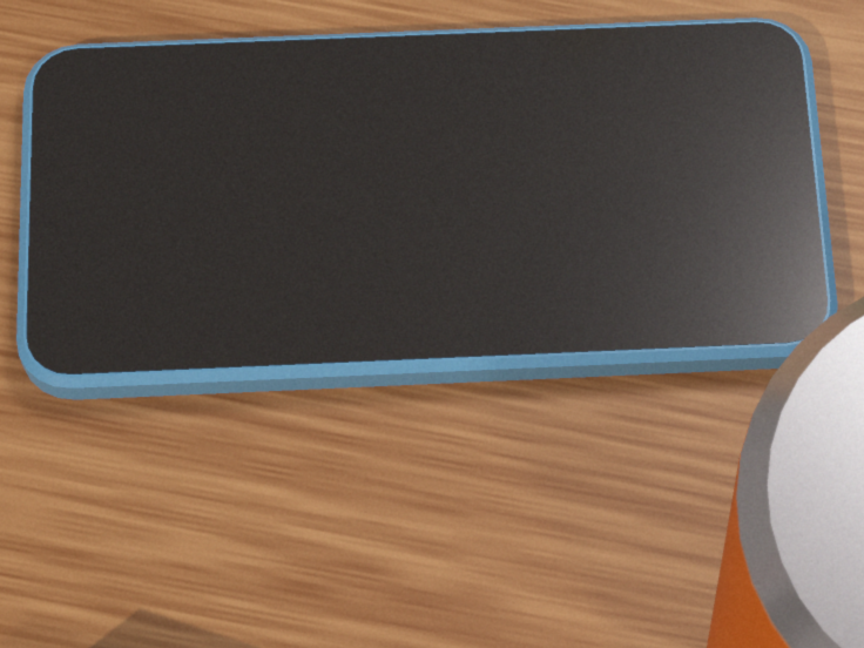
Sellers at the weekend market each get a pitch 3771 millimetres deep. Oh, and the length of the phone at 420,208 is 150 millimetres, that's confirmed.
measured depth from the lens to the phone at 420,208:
522 millimetres
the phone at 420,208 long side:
150 millimetres
